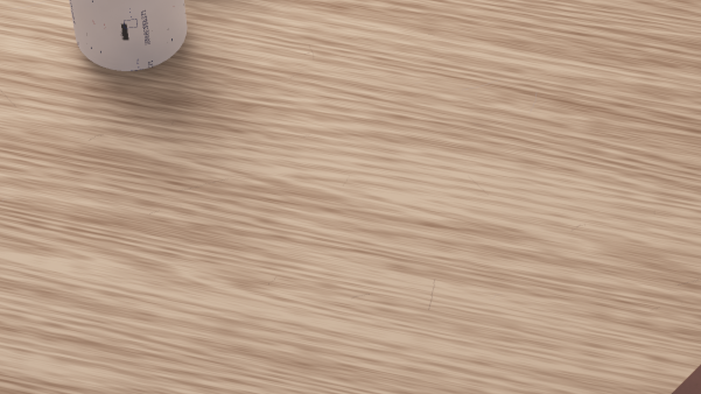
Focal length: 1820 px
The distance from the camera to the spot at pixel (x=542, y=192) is 132 cm.
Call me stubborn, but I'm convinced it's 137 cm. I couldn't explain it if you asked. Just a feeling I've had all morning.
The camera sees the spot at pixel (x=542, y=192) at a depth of 132 cm.
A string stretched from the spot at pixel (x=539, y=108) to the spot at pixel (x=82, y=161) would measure 34 cm.
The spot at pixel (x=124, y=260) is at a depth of 128 cm.
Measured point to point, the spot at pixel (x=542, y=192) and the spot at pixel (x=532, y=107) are 8 cm apart.
